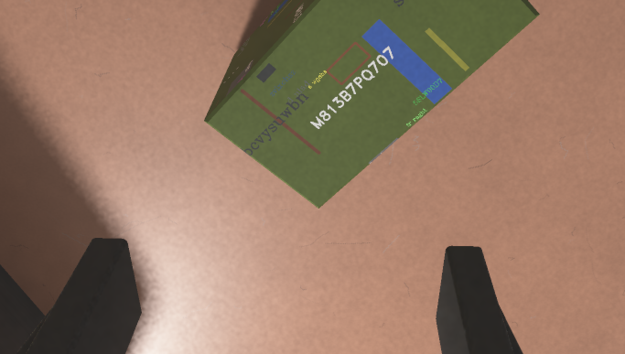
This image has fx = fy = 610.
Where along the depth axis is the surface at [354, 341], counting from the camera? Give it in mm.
241 millimetres

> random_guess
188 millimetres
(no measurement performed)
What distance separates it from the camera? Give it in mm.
241 millimetres

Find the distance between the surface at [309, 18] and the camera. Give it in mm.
127 millimetres

